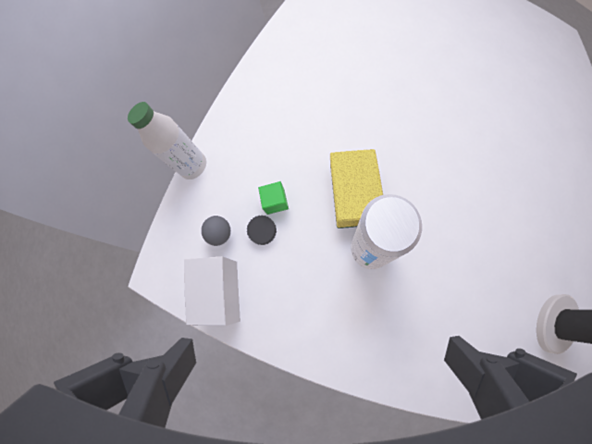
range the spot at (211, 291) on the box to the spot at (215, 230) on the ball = 0.08 m
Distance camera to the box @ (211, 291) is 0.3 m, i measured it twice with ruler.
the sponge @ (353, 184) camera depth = 0.32 m
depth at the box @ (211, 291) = 0.3 m
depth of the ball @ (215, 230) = 0.33 m
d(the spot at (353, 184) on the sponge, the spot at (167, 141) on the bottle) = 0.23 m
